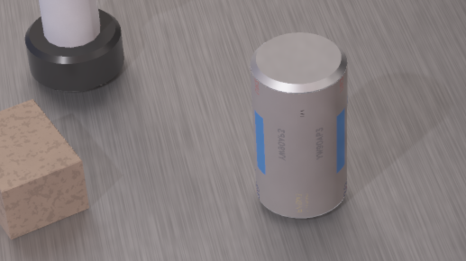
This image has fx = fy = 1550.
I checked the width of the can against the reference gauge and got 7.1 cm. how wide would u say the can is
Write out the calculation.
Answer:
Actual span ≈ 7.1 cm (given)
So the width is 7.1 cm.
